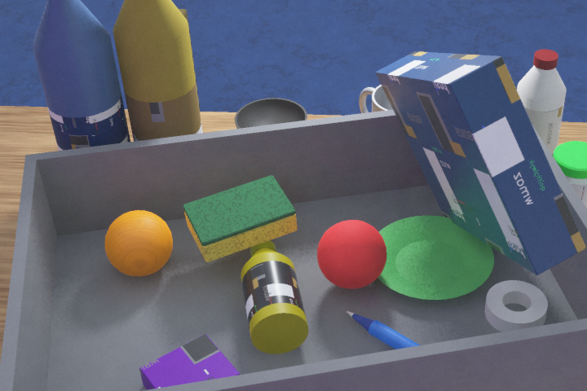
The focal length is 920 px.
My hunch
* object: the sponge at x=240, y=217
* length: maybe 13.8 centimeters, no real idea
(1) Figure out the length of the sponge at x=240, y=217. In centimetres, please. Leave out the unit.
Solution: 11.5
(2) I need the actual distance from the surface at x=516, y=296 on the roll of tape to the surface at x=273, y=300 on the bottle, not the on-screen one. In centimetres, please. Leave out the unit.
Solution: 27.7
